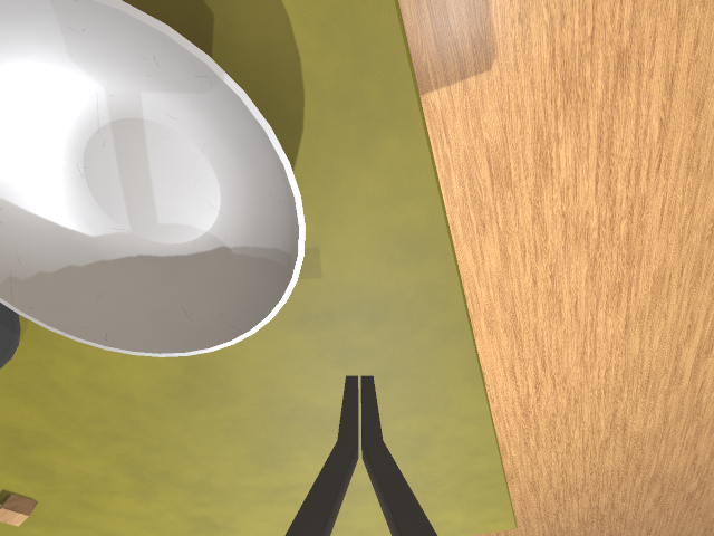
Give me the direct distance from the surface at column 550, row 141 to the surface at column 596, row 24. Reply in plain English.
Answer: A string stretched from the surface at column 550, row 141 to the surface at column 596, row 24 would measure 25.7 cm.
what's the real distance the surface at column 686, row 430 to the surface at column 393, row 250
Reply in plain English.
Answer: Taking depth into account, the surface at column 686, row 430 and the surface at column 393, row 250 are 223 cm apart.
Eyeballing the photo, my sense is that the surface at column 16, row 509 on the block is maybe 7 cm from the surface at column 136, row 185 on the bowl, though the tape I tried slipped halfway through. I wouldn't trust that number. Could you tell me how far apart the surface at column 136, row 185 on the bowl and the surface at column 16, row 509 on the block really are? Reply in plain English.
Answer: Going straight from the surface at column 136, row 185 on the bowl to the surface at column 16, row 509 on the block covers 44.7 cm.
